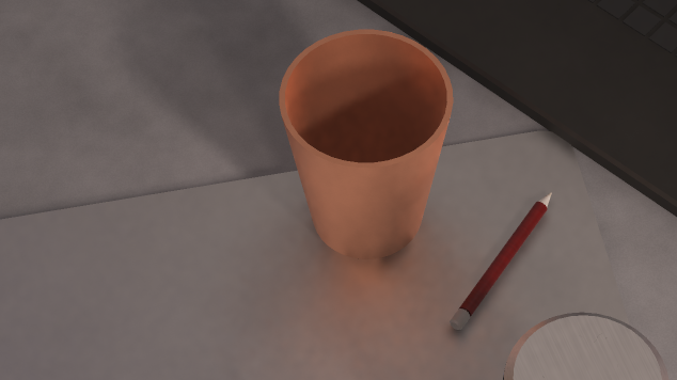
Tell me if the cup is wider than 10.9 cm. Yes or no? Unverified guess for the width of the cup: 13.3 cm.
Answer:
No
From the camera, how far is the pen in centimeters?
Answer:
The camera sees the pen at a depth of 88.1 cm.
